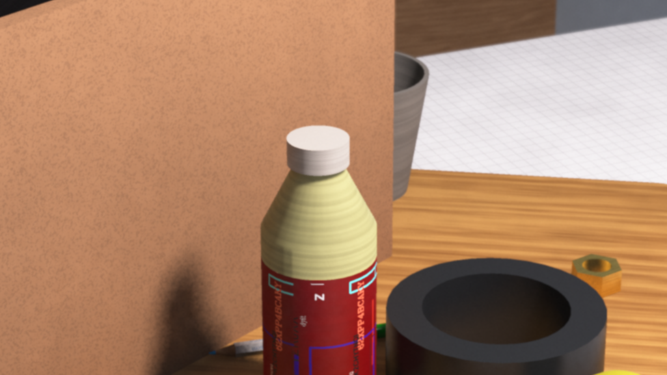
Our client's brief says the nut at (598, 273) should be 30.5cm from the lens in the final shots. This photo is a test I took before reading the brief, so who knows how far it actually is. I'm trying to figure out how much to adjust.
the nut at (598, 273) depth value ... 110.3cm
